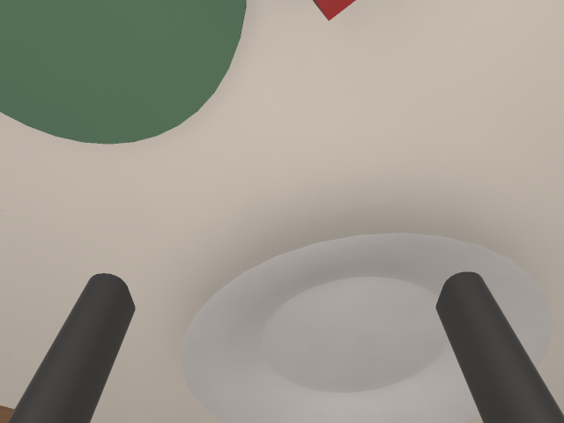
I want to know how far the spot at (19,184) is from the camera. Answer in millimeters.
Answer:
144 millimeters.
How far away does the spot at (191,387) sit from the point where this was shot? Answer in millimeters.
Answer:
195 millimeters.
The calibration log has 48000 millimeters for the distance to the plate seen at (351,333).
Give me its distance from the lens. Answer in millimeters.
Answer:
48000 millimeters can't be right. It looks like about 197 millimeters.
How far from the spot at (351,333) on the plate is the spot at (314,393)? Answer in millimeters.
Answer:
62 millimeters.
